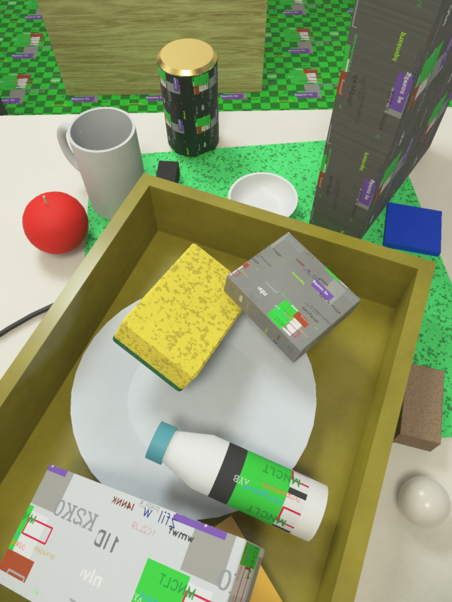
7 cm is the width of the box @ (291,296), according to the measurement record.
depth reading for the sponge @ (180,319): 32 cm
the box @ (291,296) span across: 7 cm
